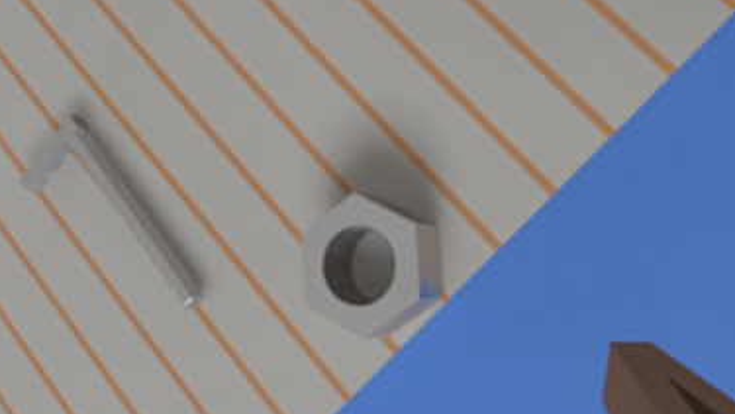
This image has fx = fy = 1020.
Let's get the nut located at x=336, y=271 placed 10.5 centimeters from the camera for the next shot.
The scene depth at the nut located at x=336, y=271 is 21.5 centimeters.
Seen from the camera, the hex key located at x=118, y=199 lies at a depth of 24.3 centimeters.
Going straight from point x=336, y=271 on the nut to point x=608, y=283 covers 5.5 centimeters.
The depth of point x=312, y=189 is 22.7 centimeters.
